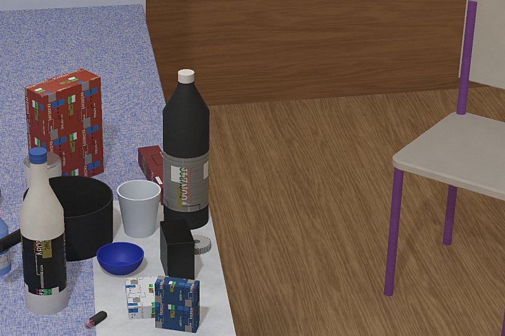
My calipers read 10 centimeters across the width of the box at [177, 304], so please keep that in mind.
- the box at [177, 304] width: 10 centimeters.
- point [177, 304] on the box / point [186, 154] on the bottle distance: 49 centimeters.
